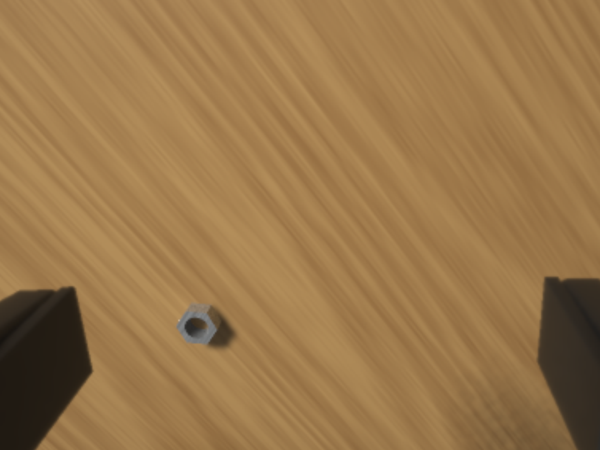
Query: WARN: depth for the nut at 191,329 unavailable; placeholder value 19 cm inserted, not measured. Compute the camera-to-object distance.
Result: 23.7 cm.
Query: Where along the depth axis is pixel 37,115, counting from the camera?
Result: 22 cm.
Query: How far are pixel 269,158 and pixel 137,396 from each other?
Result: 11.2 cm.
